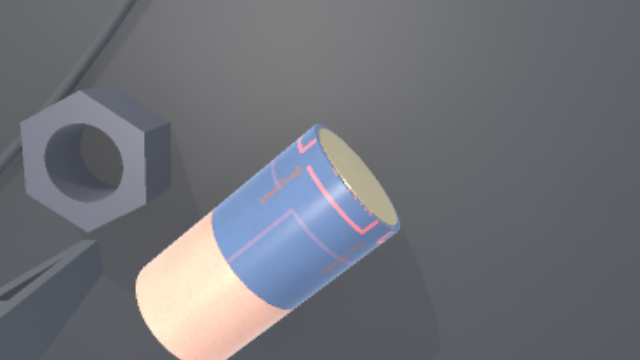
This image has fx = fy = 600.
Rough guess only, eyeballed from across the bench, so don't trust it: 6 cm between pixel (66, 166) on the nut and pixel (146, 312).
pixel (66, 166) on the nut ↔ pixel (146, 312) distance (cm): 5
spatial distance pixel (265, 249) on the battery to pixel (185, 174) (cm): 5
